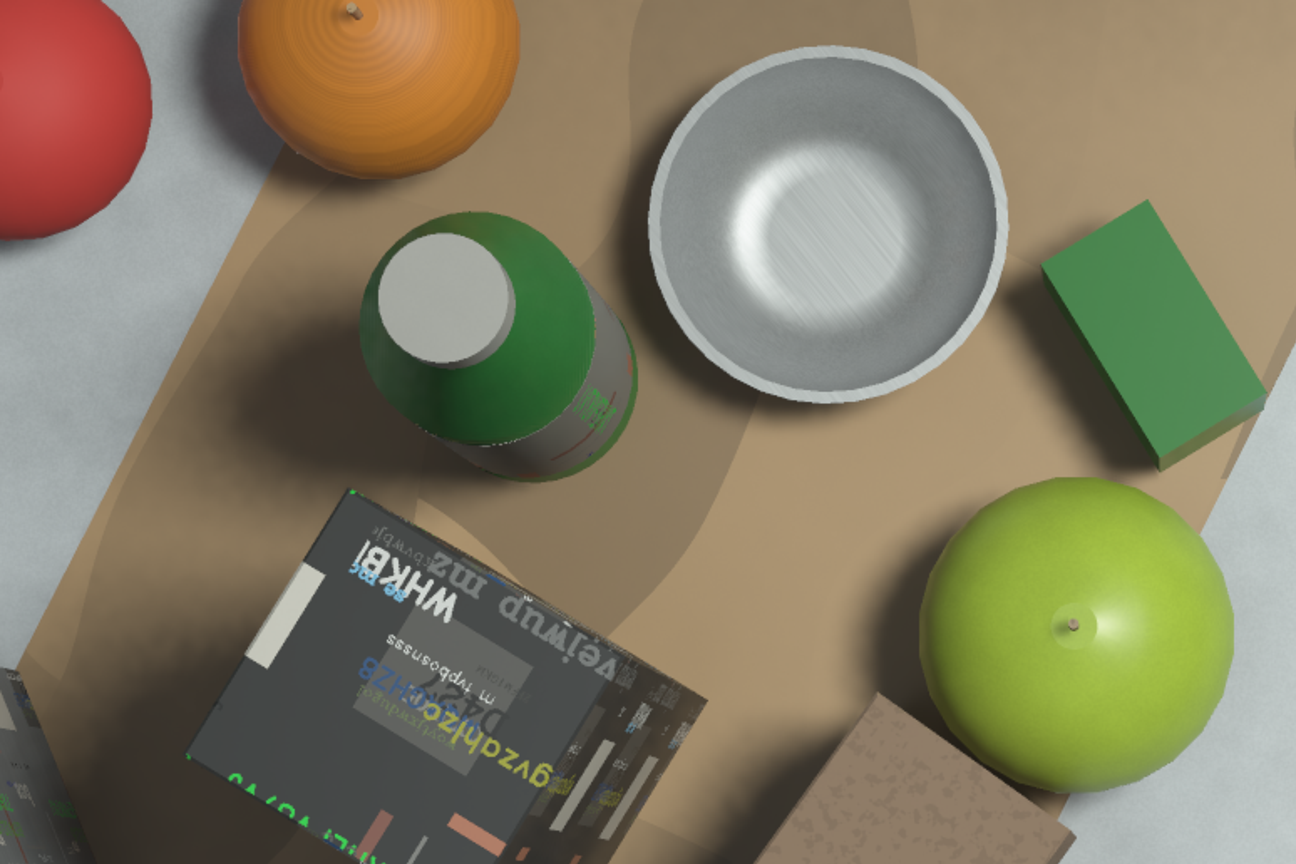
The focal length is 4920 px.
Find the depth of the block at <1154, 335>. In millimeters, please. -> 1260
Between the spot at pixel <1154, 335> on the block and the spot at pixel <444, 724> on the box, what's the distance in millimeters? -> 249
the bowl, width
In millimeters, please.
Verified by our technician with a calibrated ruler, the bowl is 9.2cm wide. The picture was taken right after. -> 92
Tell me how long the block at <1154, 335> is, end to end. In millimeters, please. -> 61
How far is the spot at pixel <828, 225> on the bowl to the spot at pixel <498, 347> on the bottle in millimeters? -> 169
